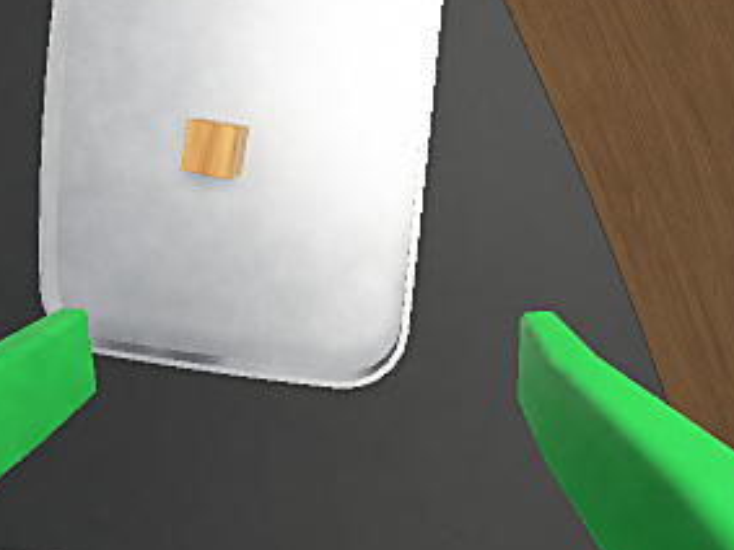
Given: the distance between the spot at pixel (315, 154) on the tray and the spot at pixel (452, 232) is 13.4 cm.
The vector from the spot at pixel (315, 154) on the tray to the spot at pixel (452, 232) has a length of 13.4 cm.
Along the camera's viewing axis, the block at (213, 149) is 54.1 cm out.
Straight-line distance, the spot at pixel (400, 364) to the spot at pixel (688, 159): 143.7 cm.
